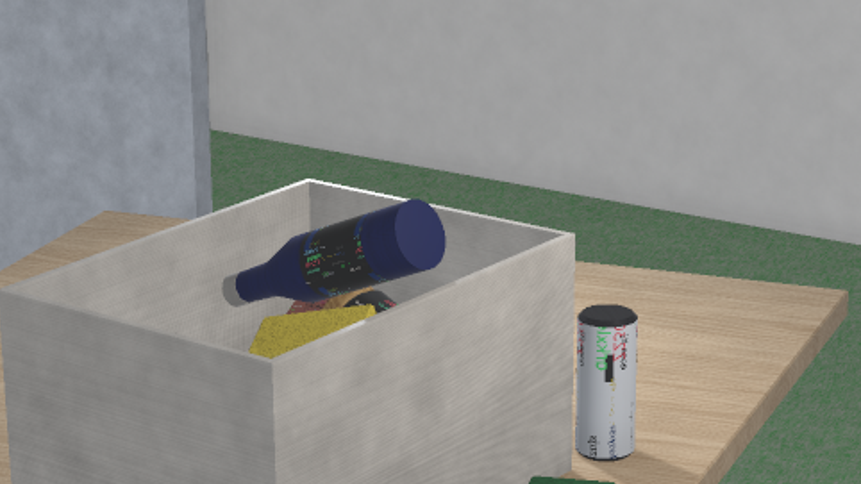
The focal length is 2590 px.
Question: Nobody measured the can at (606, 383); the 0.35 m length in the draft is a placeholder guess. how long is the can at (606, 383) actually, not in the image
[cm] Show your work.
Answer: Depth ≈ 230.2 cm
Endpoints: (604, 461), (608, 304)
Span in the image = √((608 − 604)² + (461 − 304)²) = 157 px
Physical span = depth × span in the image / focal length = 230.2 × 157 / 2590 = 14.0 cm
